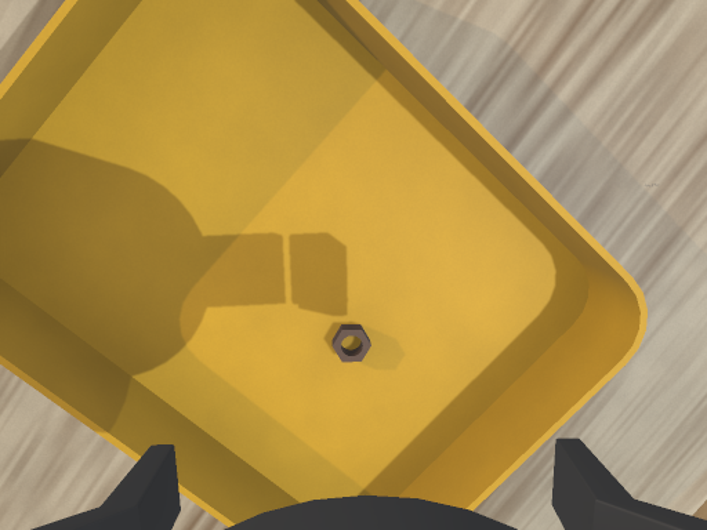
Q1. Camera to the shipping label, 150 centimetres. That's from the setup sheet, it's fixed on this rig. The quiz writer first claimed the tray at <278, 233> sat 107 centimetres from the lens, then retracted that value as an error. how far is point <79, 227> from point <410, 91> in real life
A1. 12.8 centimetres.

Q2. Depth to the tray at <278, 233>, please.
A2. 21 centimetres.

